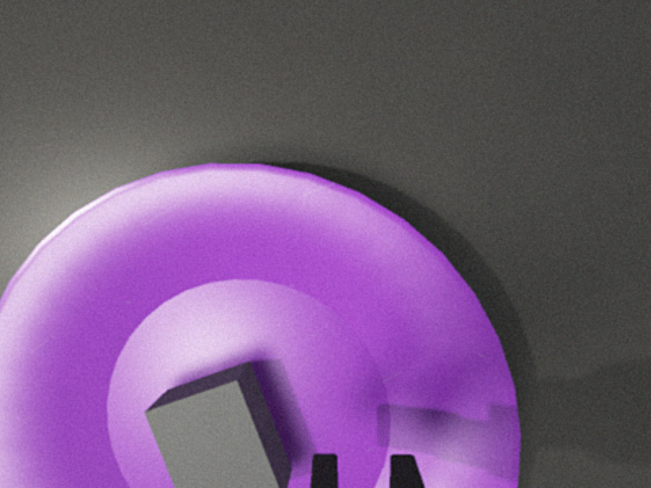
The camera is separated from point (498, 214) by 17 cm.
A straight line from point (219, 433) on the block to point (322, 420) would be 4 cm long.
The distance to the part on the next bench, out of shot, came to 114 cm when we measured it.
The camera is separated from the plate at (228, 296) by 18 cm.
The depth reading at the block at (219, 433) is 16 cm.
